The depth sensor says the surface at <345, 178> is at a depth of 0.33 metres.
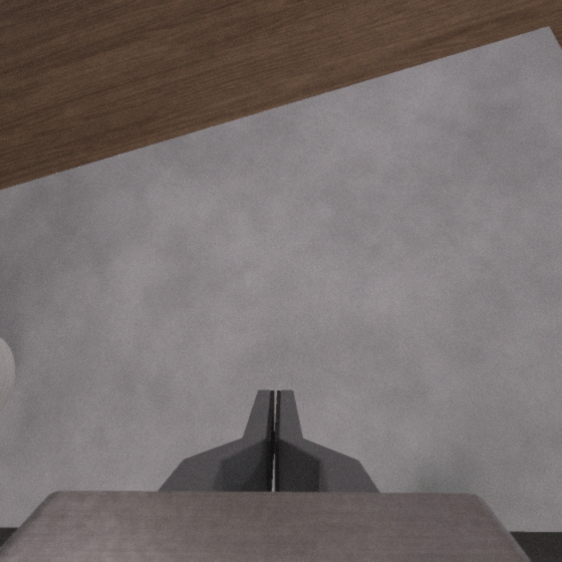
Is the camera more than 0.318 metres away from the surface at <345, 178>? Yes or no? Yes
